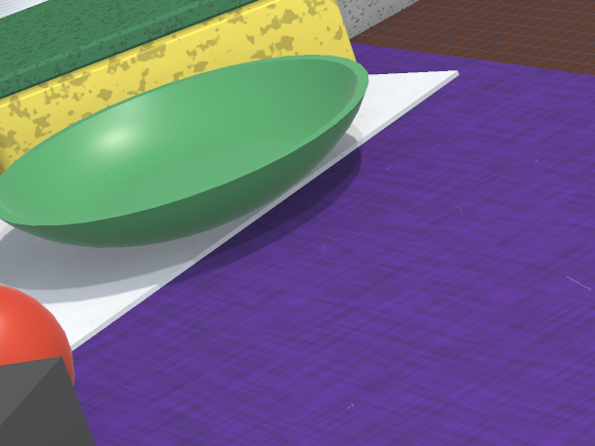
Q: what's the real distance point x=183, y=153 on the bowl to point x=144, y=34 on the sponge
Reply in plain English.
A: Around 38 millimetres.
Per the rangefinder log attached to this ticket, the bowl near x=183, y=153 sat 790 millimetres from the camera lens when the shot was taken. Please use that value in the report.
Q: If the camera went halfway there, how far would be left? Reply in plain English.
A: Going by the figure you gave, it's 395 millimetres.
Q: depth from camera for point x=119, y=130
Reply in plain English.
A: The camera is 797 millimetres from point x=119, y=130.
